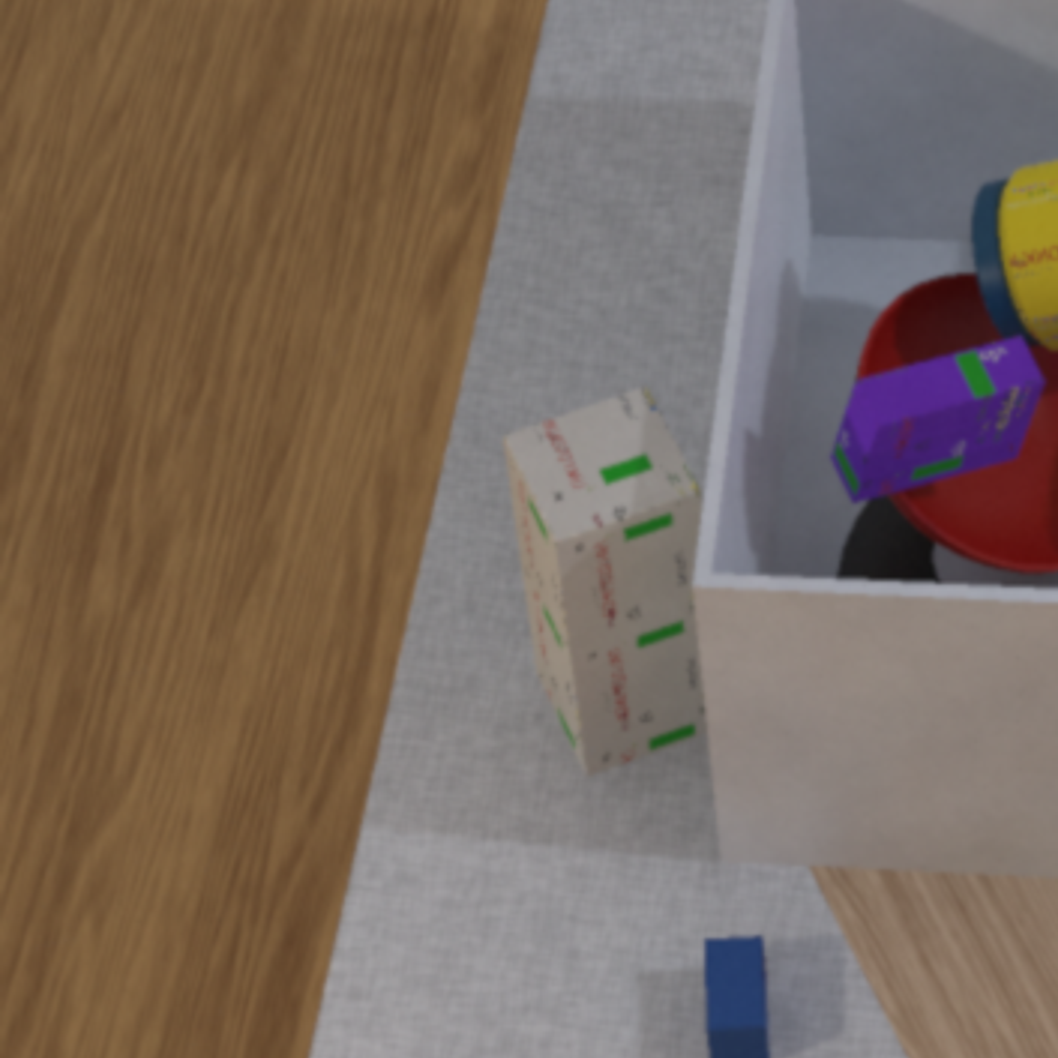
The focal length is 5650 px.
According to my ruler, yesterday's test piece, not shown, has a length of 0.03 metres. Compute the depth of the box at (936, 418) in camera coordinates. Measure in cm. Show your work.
True size ≈ 10.0 cm
Edge pixels: (834, 447), (1039, 390)
Size in the image = √((1039 - 834)² + (447 - 390)²) = 213 px
Depth = focal length × true size / size in the image = 5650 × 10.0 / 213 = 265.3 cm
